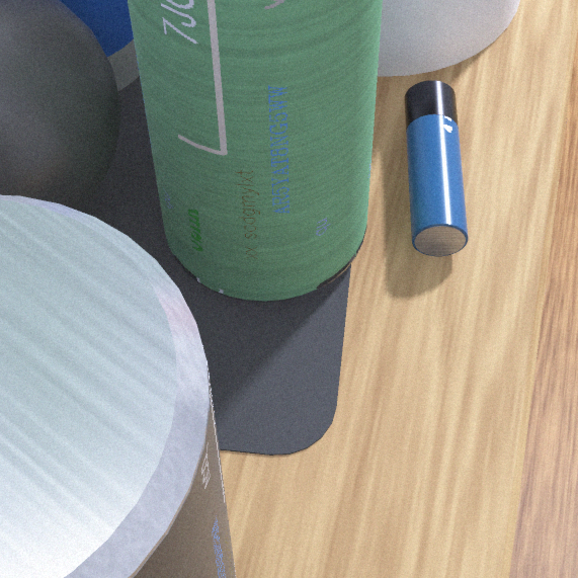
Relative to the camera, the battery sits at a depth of 30.3 cm.
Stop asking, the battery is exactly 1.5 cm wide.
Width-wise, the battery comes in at 1.5 cm.
